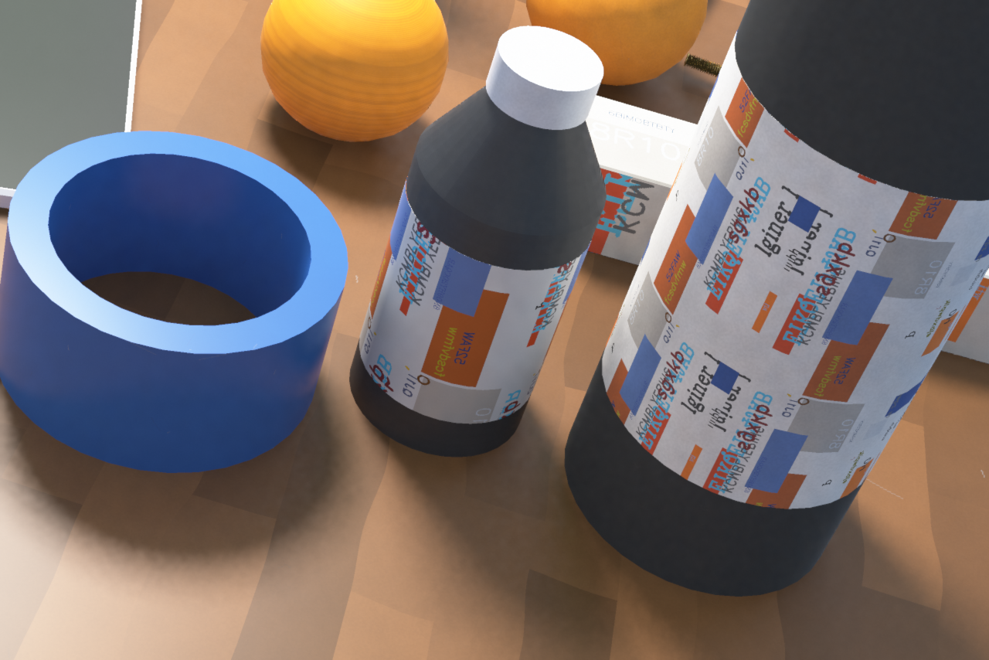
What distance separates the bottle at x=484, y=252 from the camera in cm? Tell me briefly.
51 cm or so.
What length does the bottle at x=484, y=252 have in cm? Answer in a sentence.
It's 13.6 cm long.
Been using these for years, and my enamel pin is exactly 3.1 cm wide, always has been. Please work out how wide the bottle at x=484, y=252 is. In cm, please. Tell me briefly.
Close to 5.5 cm.
